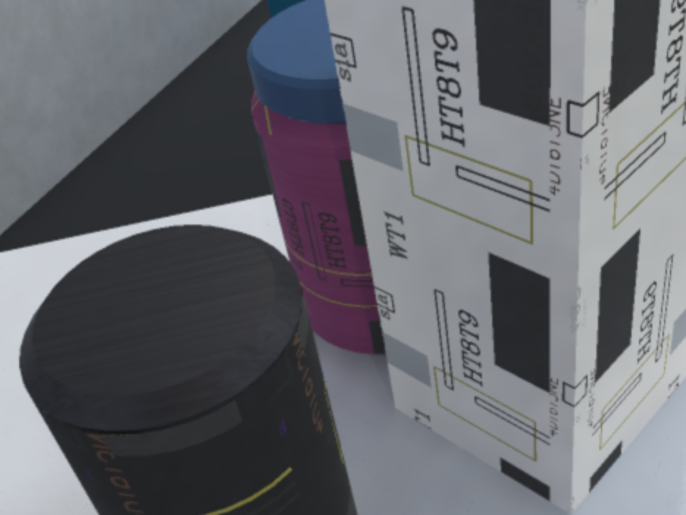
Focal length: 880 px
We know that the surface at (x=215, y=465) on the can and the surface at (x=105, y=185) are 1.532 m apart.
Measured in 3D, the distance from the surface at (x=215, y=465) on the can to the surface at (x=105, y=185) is 1.532 m.
